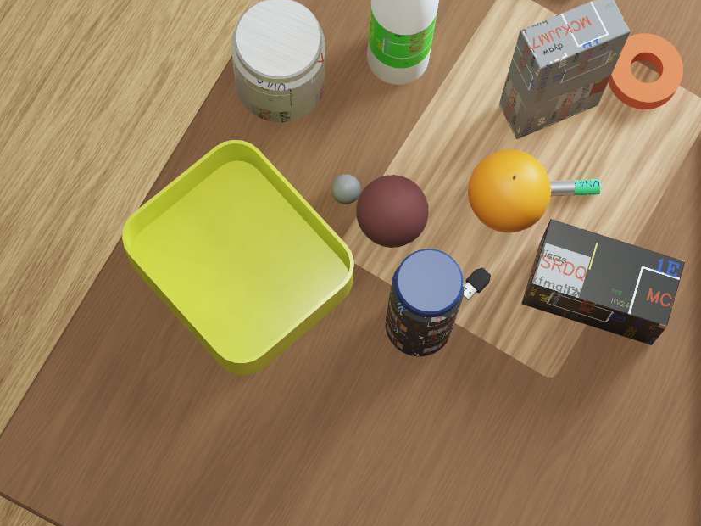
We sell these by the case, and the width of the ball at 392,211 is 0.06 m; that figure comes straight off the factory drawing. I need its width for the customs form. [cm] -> 6 cm
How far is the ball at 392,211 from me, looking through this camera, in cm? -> Approximately 139 cm
